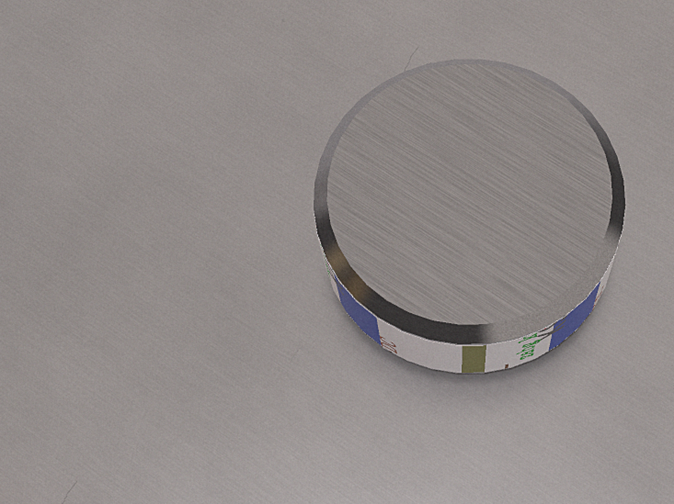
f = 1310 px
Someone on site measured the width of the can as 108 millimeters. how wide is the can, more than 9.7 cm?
Yes
